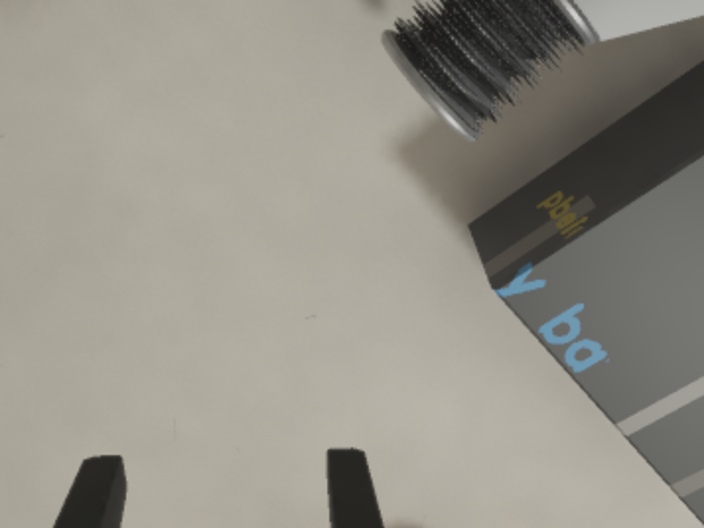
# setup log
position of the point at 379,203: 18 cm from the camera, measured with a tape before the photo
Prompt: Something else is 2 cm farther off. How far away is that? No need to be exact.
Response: 20 cm

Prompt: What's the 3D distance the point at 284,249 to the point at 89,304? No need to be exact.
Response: roughly 5 cm

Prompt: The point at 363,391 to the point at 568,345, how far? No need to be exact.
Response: roughly 6 cm

